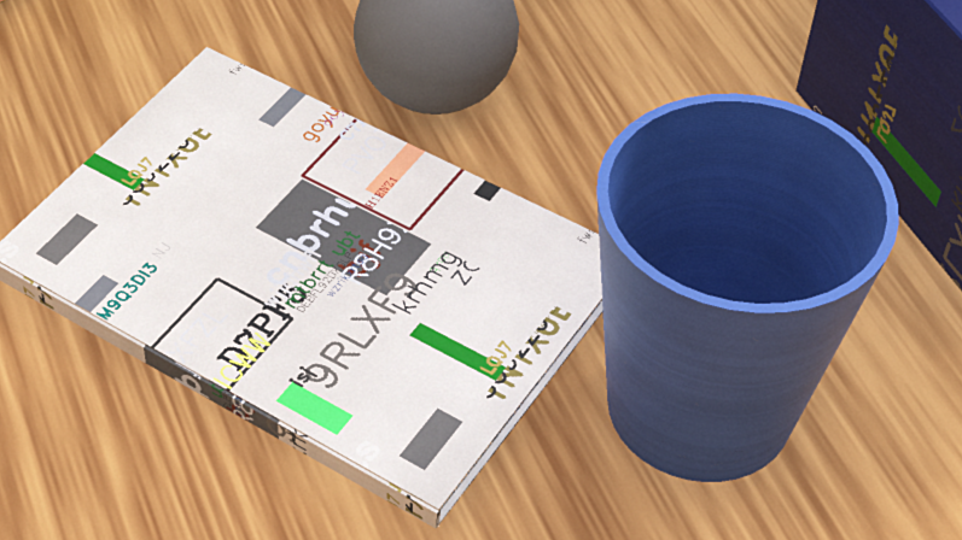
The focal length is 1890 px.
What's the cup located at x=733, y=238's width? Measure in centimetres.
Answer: About 7.4 cm.
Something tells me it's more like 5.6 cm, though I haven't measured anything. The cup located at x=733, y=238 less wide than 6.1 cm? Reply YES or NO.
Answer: NO.
